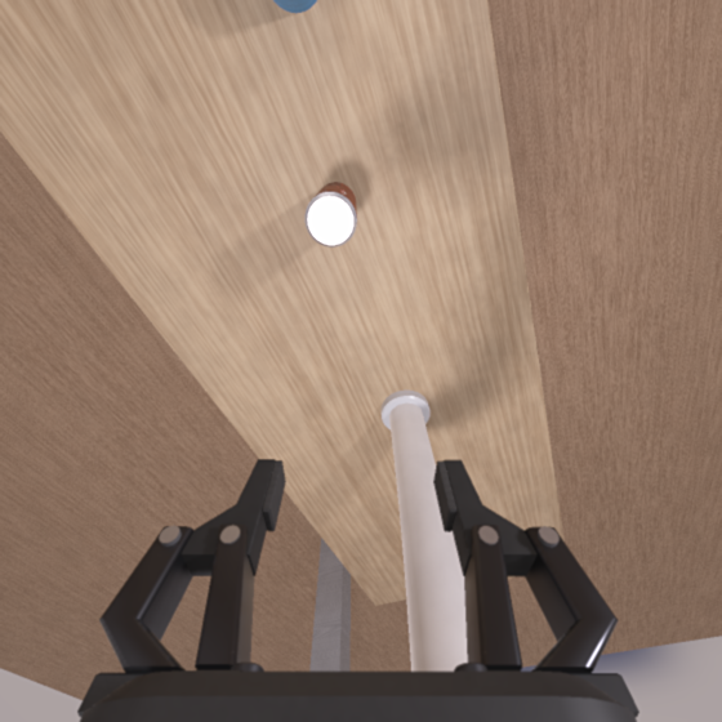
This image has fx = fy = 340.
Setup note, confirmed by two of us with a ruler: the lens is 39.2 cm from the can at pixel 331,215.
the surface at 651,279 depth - 148.1 cm
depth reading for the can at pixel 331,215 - 39.2 cm
